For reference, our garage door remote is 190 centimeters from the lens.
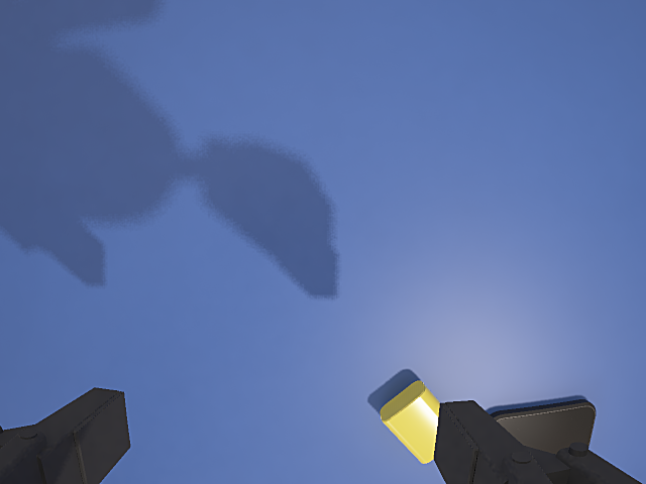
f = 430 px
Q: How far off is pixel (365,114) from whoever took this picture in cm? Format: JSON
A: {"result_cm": 19.8}
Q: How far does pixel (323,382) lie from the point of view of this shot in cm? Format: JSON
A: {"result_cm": 20.4}
